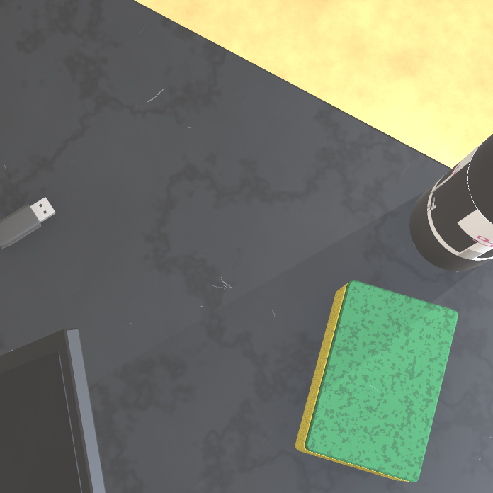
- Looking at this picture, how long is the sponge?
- 108 mm
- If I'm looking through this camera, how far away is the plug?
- 643 mm
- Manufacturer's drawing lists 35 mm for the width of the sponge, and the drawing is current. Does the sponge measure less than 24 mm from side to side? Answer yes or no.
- no
